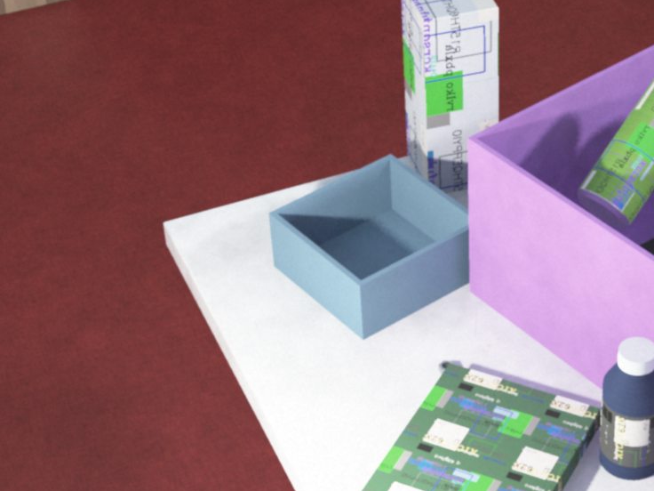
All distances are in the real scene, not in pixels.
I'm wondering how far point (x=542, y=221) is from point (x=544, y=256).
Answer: roughly 0.1 ft
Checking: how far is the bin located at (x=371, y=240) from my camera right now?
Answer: The bin located at (x=371, y=240) sits about 5.6 ft away.
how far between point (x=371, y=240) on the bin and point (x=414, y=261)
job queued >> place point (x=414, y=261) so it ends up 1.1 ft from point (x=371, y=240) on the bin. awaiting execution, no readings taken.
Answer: About 0.4 ft apart.
